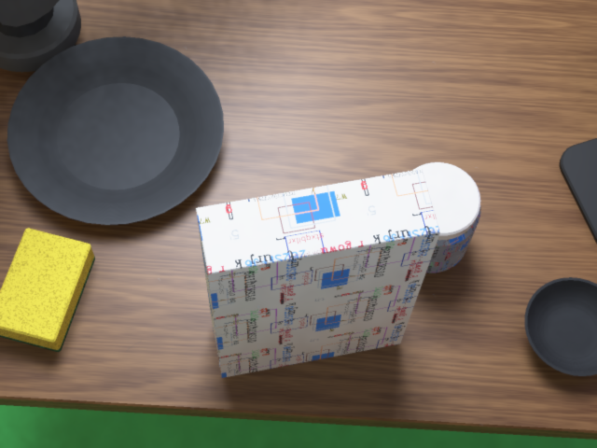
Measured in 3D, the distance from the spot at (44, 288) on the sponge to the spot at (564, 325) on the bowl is 540 mm.
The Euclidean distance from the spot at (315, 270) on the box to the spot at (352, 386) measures 256 mm.
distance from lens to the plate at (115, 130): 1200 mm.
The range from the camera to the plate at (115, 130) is 1200 mm.
